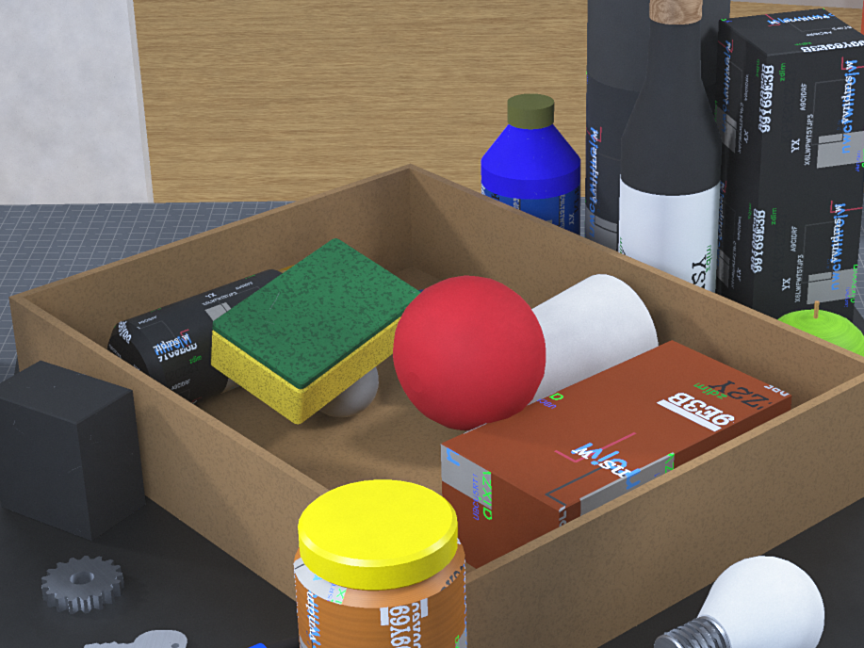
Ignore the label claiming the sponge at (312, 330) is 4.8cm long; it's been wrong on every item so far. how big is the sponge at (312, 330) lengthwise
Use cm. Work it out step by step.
Depth ≈ 108.4 cm
Endpoints: (241, 384), (388, 272)
Span in pixels = √((388 − 241)² + (384 − 272)²) = 185 px
Focal length ≈ 1920 px
Physical span = depth × span in pixels / focal length = 108.4 × 185 / 1920 = 10.4 cm
